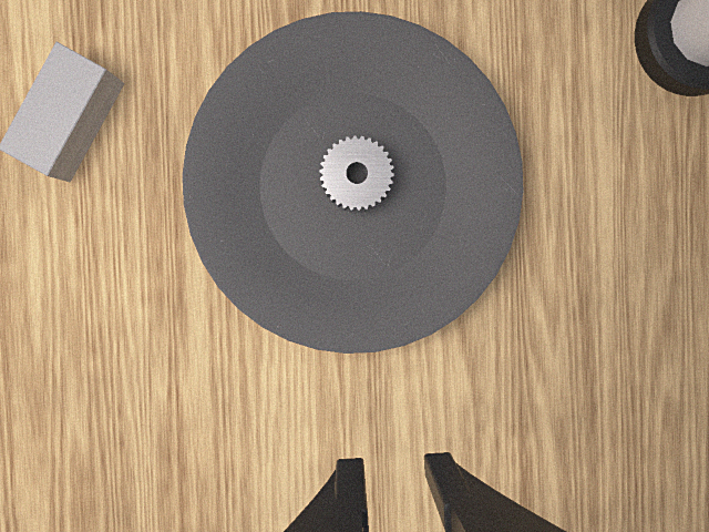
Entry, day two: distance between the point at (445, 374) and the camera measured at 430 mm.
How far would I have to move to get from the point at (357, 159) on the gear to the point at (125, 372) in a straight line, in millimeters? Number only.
261

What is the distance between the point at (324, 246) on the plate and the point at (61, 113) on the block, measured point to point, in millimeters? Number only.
224

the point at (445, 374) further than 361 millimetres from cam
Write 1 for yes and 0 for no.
1

